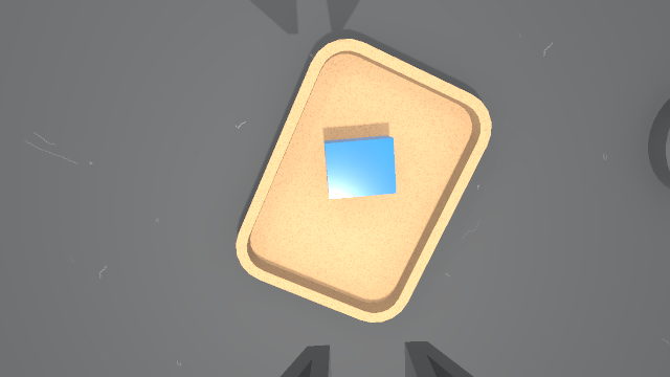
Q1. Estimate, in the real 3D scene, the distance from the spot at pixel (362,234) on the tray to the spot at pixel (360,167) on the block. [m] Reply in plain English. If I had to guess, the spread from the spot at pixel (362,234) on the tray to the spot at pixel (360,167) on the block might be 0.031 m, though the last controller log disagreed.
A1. The direct distance between the spot at pixel (362,234) on the tray and the spot at pixel (360,167) on the block works out to 0.061 m.

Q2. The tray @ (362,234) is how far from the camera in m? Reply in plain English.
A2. The tray @ (362,234) is at a depth of 0.329 m.

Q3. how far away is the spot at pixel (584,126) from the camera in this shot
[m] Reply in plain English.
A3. Measured from the camera, the spot at pixel (584,126) is 0.324 m away.

